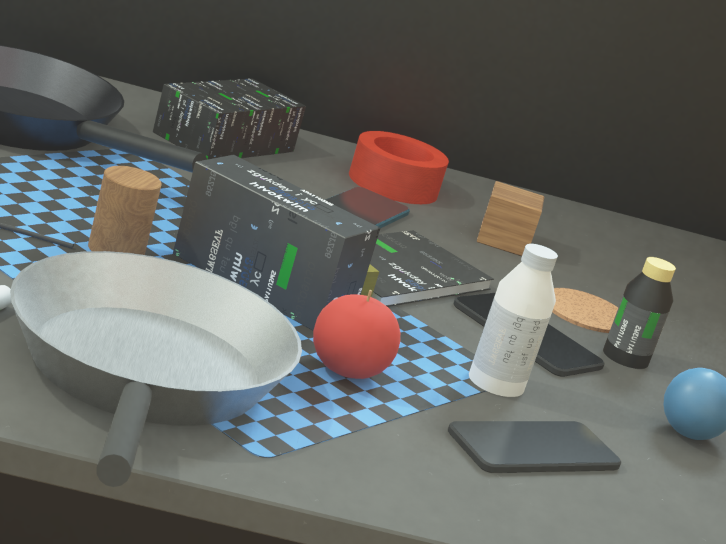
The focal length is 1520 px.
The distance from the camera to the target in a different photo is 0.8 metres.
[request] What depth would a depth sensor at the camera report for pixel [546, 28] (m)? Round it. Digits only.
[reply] 1.9
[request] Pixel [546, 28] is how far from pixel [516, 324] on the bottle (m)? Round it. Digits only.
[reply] 0.7
